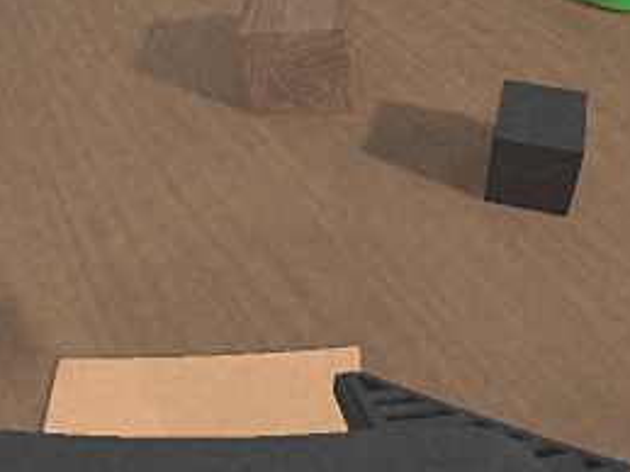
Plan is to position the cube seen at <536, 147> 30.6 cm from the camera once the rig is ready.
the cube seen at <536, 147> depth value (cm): 22
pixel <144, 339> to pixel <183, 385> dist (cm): 2.7
